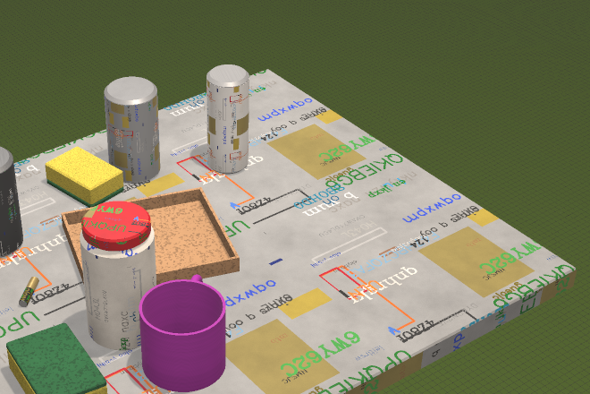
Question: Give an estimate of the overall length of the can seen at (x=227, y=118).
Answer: 0.5 feet

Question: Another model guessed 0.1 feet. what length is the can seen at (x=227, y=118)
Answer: 0.5 feet

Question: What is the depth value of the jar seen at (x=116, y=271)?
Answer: 4.1 feet

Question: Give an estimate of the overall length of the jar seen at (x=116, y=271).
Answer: 0.5 feet

